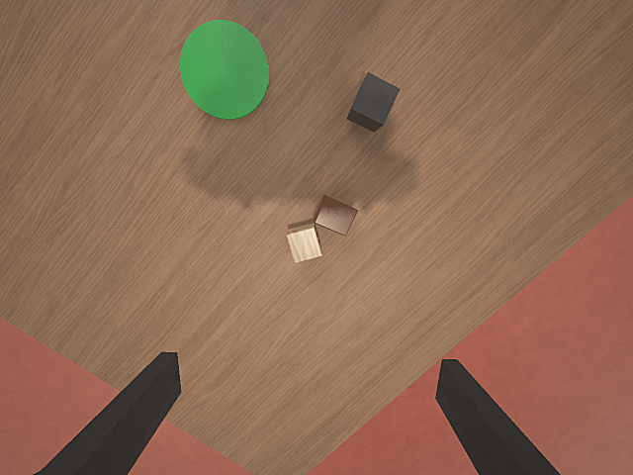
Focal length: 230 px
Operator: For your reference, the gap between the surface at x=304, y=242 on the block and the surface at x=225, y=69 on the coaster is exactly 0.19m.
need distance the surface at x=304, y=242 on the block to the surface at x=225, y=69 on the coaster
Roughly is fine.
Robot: It's 0.19m, as stated.
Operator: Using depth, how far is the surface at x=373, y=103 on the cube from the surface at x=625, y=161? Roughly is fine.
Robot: I get 0.31m.
